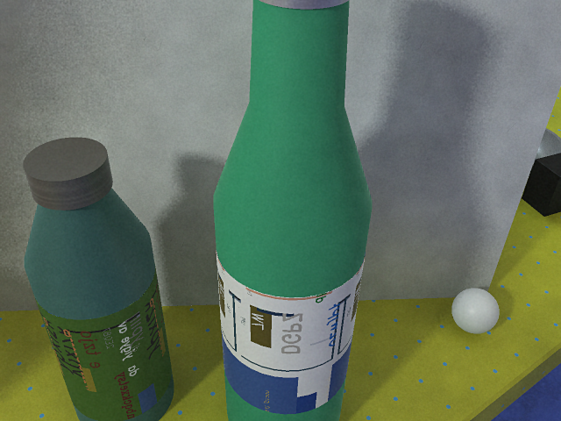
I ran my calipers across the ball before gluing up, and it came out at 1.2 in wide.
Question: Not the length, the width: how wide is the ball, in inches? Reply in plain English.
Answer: In reality, the ball is 1.2 in wide.

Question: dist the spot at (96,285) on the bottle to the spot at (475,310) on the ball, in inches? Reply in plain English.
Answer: A string stretched from the spot at (96,285) on the bottle to the spot at (475,310) on the ball would measure 9.8 in.

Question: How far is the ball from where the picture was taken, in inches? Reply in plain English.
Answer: The z-distance from the camera to the ball is 15 in.

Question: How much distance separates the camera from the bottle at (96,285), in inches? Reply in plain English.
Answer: The distance from the camera to the bottle at (96,285) is 10.2 in.

